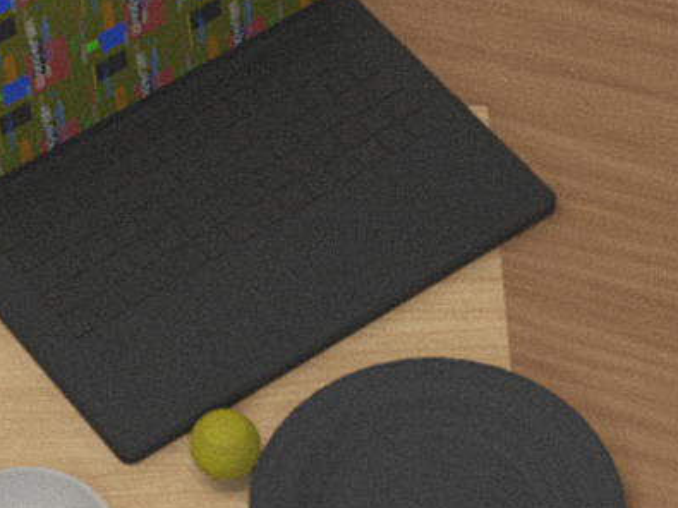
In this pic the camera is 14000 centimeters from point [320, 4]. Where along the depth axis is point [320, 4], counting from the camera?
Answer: I think there's been a mix-up: it looks like 194 centimeters, not 14000 centimeters.
